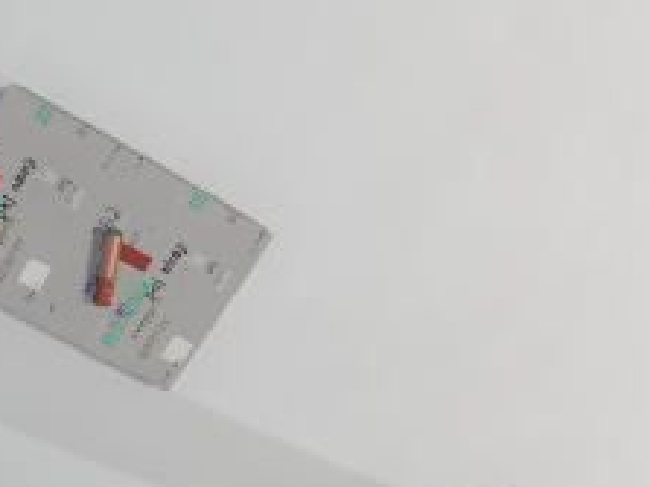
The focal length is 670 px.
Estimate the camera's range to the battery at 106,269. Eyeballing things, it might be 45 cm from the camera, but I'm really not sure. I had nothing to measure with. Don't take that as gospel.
35.9 cm
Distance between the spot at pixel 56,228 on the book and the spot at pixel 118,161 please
5.2 cm
